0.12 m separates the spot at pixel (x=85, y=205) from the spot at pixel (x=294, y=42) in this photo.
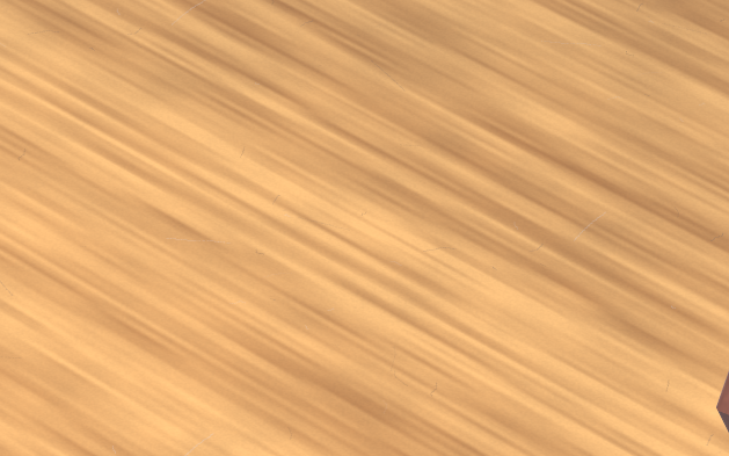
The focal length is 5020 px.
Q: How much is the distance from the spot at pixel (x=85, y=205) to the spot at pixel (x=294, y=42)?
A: 0.12 m
